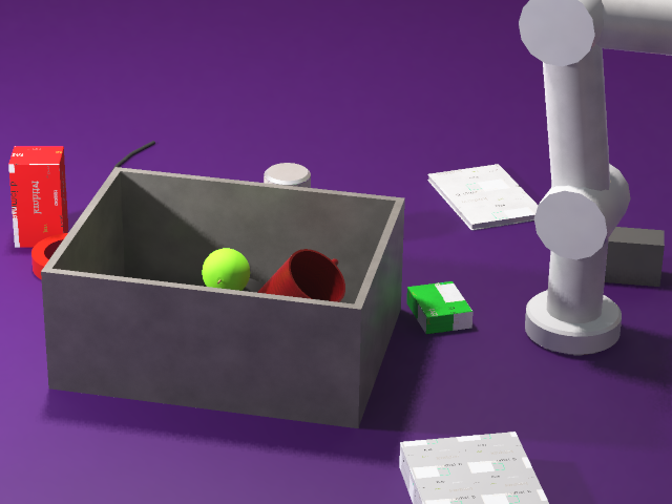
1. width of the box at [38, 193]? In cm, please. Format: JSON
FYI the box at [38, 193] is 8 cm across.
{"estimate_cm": 8}
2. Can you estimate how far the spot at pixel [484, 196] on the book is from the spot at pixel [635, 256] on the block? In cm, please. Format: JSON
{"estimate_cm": 33}
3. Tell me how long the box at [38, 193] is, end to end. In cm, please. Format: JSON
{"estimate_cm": 14}
